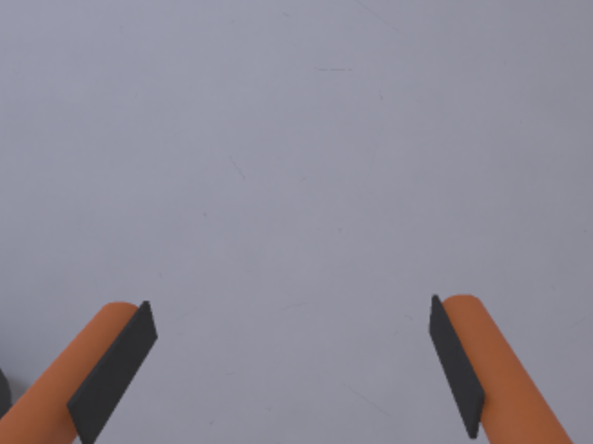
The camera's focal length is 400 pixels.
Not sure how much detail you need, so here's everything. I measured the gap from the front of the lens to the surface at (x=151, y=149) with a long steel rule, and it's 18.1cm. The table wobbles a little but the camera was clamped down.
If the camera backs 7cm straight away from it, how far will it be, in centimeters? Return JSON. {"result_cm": 25.1}
